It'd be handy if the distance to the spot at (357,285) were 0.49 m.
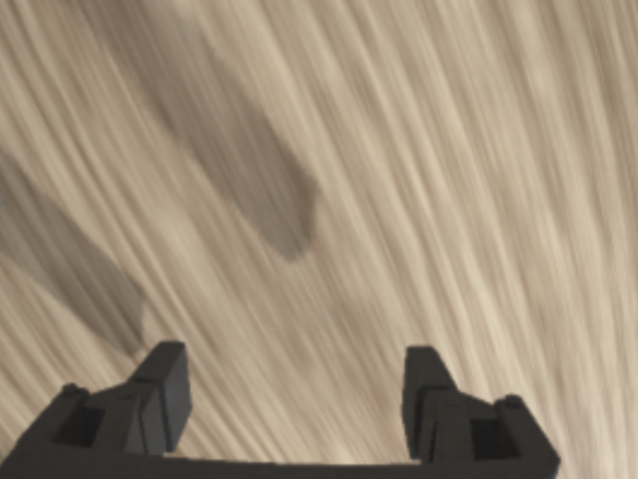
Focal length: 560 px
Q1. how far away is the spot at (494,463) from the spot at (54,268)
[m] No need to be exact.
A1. approx 0.13 m

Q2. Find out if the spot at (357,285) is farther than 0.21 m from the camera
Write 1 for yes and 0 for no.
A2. 0

